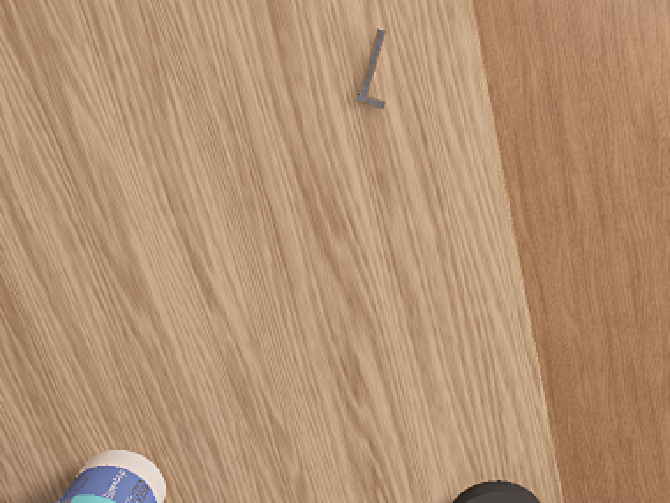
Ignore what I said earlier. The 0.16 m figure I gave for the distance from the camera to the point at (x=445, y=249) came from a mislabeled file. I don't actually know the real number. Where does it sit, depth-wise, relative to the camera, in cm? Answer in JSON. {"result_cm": 36}
